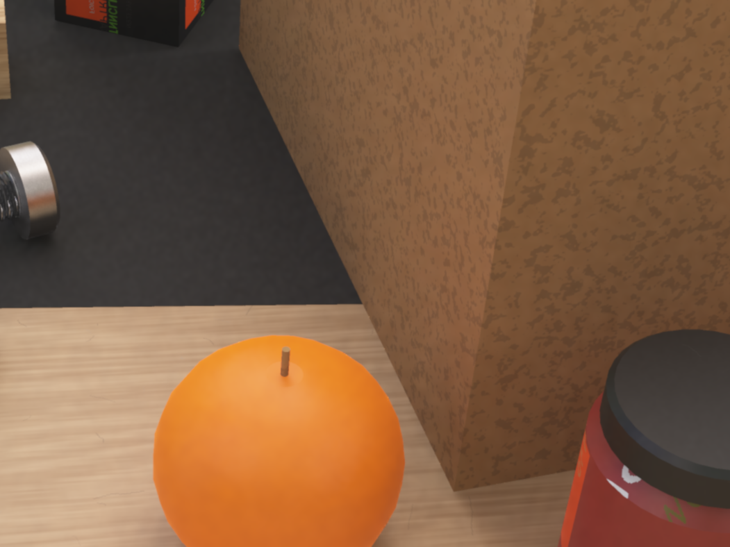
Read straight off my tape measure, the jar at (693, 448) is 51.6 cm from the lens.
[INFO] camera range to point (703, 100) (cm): 55.7
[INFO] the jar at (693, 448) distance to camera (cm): 51.6
